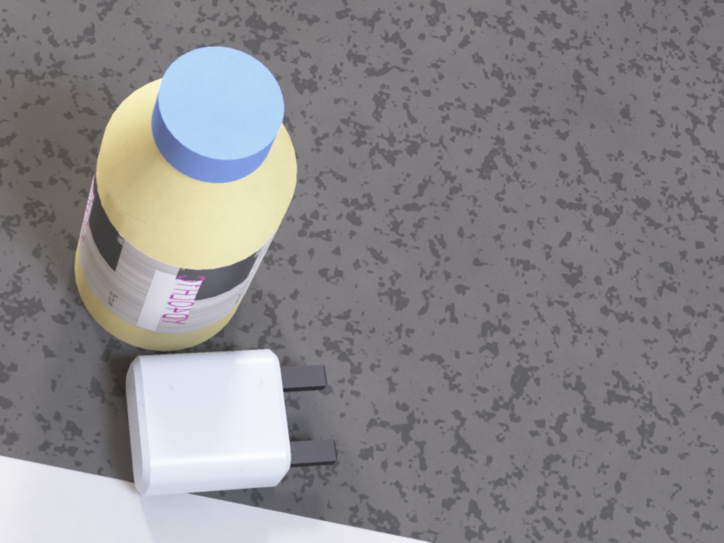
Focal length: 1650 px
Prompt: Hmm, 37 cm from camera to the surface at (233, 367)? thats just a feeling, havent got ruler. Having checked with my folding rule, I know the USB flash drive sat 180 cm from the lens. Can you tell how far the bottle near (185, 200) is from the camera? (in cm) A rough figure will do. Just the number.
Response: 40

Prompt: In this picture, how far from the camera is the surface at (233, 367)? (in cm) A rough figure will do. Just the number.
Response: 45

